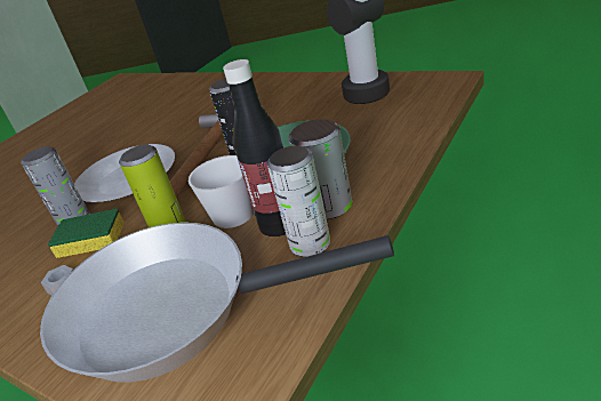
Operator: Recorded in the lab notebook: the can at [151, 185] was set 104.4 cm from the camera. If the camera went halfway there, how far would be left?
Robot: 52.2 cm.
